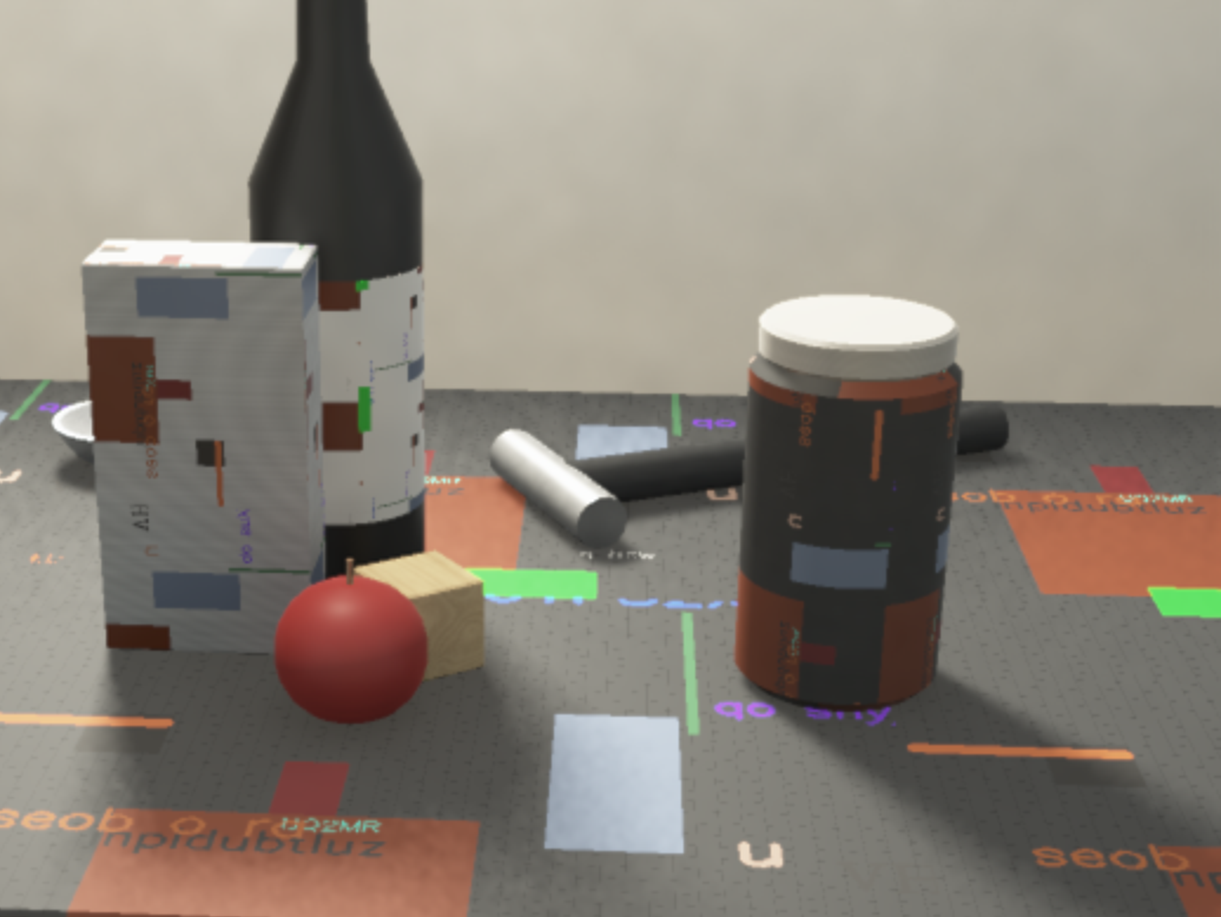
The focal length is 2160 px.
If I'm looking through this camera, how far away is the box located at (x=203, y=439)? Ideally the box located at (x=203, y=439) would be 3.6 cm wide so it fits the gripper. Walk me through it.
Actual size ≈ 9.4 cm
Endpoints: (95, 450), (321, 444)
Size in pixels = √((321 − 95)² + (450 − 444)²) = 226 px
Depth = focal length × actual size / size in pixels = 2160 × 9.4 / 226 = 89.8 cm
